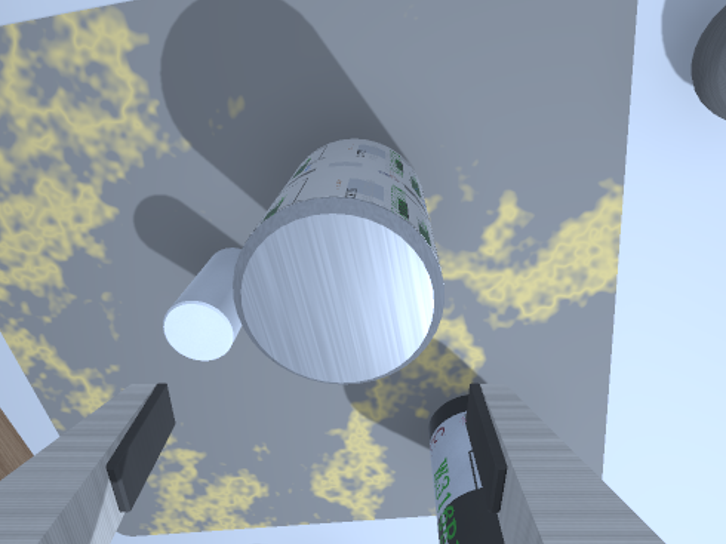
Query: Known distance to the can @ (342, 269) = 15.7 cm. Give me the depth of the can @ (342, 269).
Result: 15.7 cm
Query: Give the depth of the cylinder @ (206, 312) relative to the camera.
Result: 22 cm
